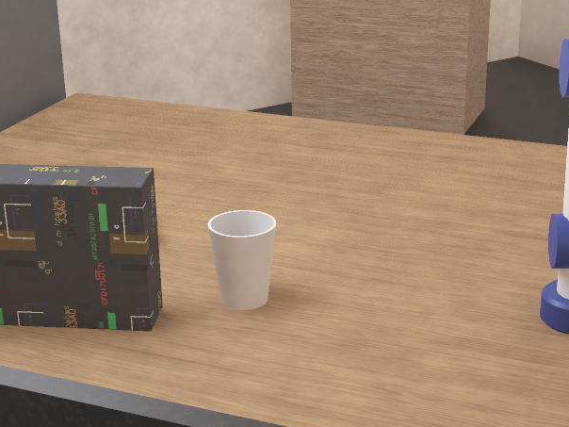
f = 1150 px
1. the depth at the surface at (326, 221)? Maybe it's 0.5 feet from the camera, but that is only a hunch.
5.1 feet
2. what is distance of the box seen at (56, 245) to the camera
4.1 feet
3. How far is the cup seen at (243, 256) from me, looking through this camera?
4.2 feet
